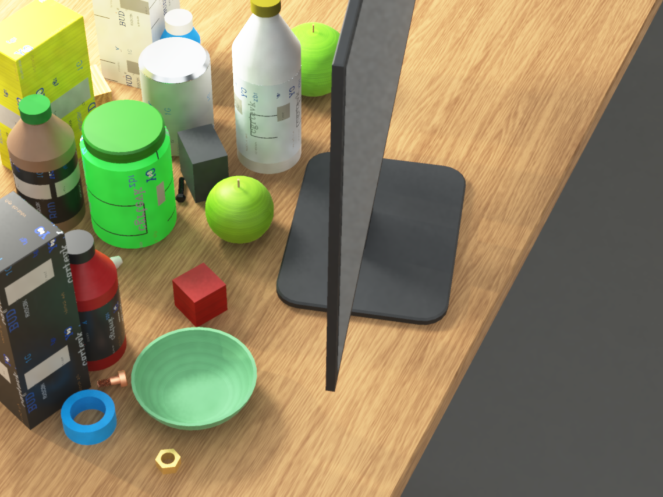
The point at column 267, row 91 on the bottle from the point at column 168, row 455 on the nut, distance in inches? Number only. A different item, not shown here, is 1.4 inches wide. 15.4
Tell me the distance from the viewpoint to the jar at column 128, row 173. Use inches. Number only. 53.4
